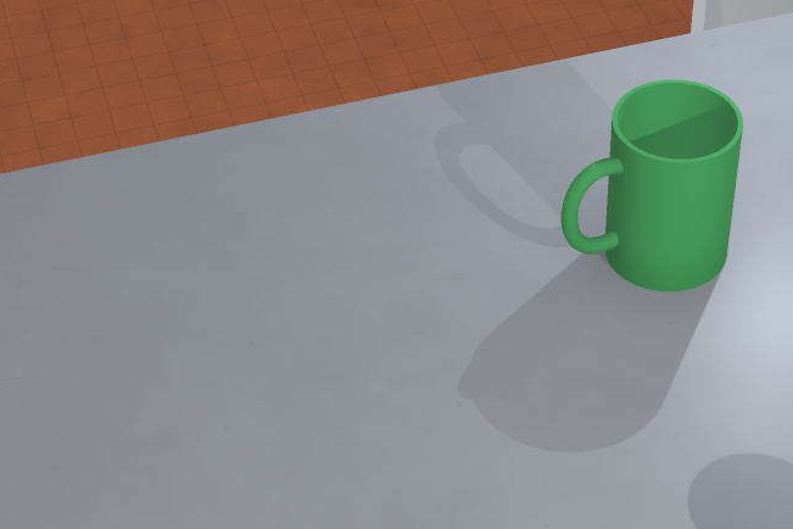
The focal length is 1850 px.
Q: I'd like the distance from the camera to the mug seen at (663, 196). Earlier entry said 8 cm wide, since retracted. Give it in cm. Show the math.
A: Real span ≈ 9.4 cm
Endpoints: (579, 174), (734, 193)
Span in the image = √((734 - 579)² + (193 - 174)²) = 156 px
Distance from the camera = focal length × real span / span in the image = 1850 × 9.4 / 156 = 111.5 cm
